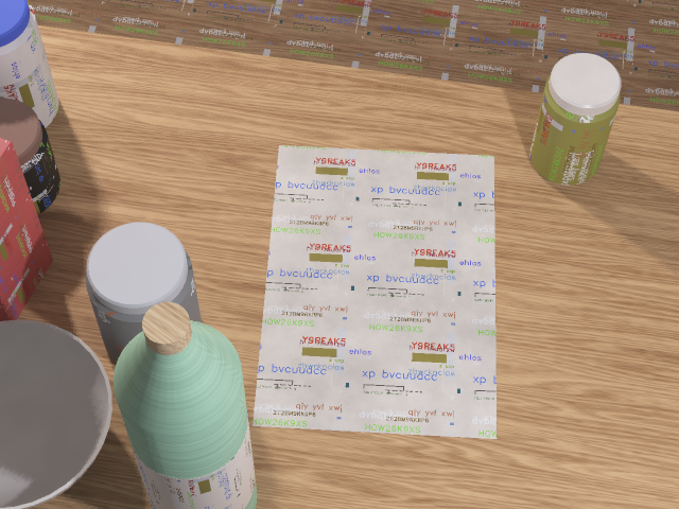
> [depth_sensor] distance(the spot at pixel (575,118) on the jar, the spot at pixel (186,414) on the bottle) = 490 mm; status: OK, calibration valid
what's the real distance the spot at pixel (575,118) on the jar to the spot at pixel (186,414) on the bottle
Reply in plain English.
It's 490 mm.
